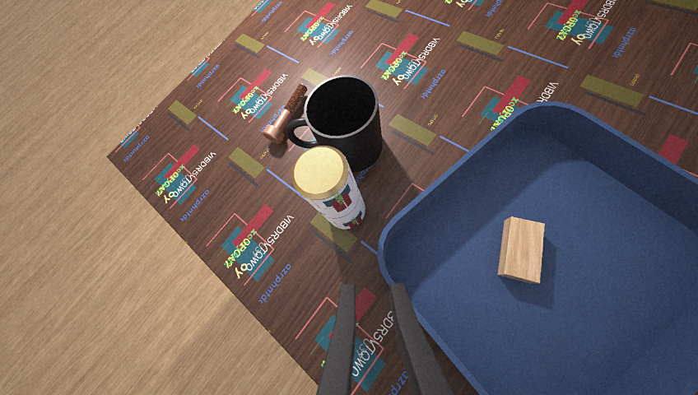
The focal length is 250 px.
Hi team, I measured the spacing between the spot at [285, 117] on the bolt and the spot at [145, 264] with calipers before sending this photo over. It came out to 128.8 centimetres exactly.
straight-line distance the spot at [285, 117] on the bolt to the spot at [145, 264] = 128.8 centimetres
